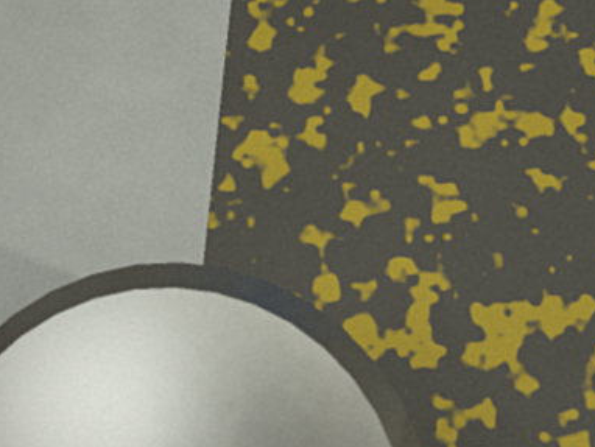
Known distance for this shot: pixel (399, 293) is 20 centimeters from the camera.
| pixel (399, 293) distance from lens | 20 centimeters |
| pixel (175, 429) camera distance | 9 centimeters |
